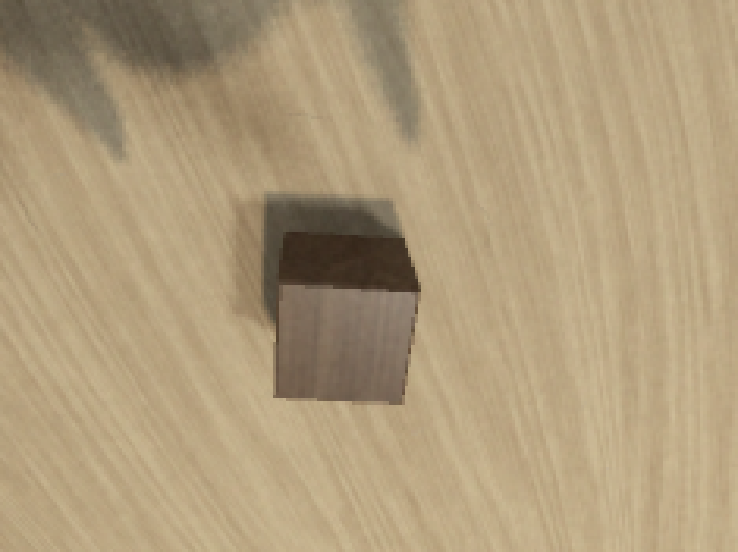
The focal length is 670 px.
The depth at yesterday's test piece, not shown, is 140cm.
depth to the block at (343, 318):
21cm
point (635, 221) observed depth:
26cm
